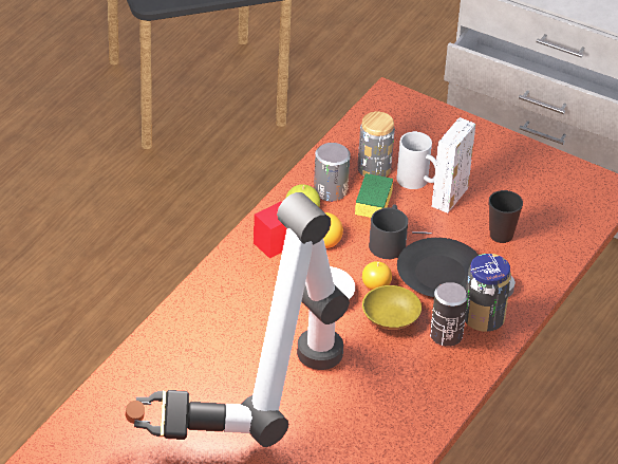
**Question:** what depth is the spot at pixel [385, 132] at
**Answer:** 4.6 m.

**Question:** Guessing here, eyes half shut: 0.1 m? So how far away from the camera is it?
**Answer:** 4.6 m.

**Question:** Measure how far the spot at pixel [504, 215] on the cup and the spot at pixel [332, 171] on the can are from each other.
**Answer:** 0.38 m.

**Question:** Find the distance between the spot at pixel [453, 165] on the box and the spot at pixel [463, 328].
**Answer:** 0.4 m.

